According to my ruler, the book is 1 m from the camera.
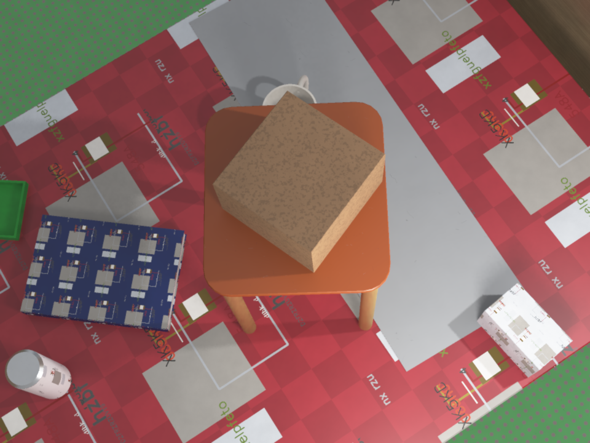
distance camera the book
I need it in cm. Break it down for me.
Depth ≈ 100.0 cm, as given
So the depth is 100.0 cm.
